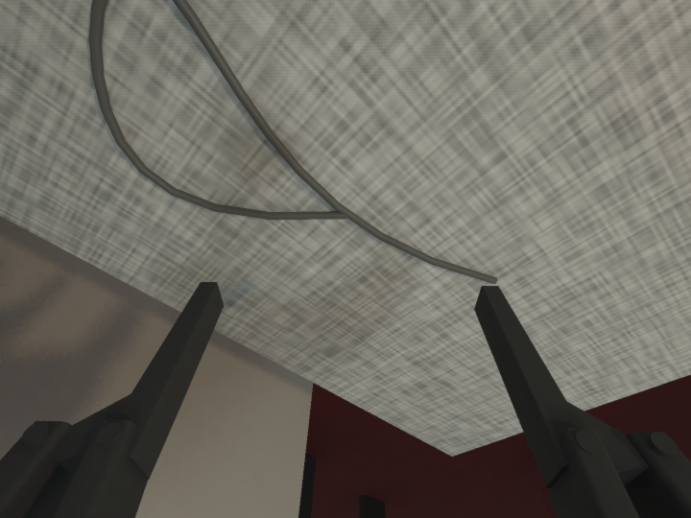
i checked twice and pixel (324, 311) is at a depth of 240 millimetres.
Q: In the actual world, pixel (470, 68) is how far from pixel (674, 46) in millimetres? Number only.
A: 80
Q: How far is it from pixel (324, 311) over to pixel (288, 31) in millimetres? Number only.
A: 164
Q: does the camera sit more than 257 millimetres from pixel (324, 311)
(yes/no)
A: No.
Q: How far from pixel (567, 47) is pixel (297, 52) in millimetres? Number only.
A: 110
